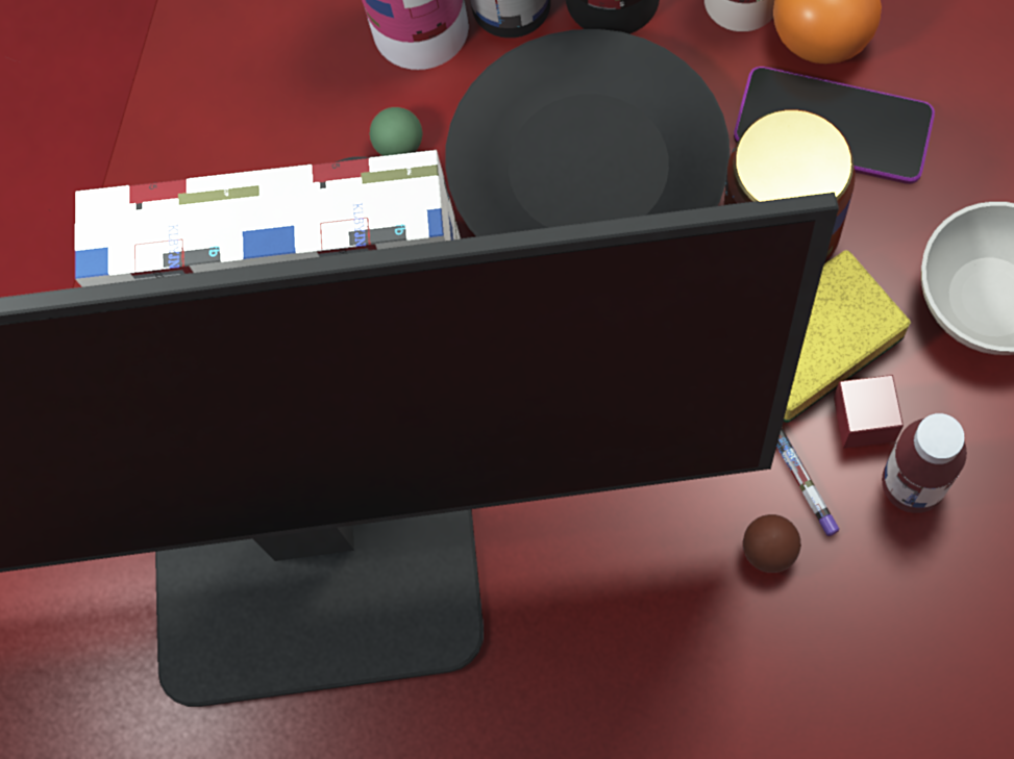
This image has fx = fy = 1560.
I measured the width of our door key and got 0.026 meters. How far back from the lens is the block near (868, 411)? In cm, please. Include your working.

Physical span ~ 4.3 cm
Edges: (837, 415), (899, 407)
Apparent span = sqrt((899 - 837)**2 + (415 - 407)**2) = 63 px
Depth = focal length * physical span / apparent span = 1560 * 4.3 / 63 = 106.5 cm
